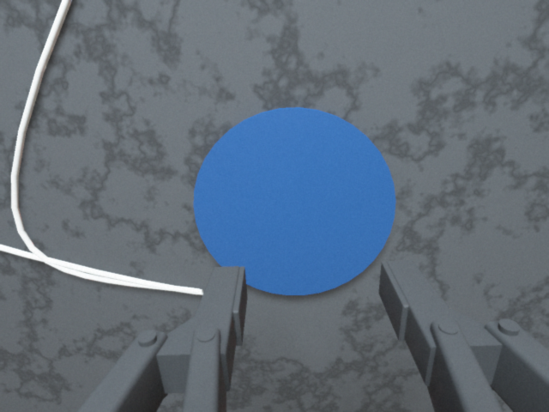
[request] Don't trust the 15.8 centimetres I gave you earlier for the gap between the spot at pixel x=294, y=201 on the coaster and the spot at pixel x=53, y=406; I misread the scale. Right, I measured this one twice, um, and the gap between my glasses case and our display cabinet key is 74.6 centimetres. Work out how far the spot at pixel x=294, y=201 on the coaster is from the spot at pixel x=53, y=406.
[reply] My estimate is 22.4 centimetres.
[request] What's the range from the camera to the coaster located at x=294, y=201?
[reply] That's 17.5 centimetres.
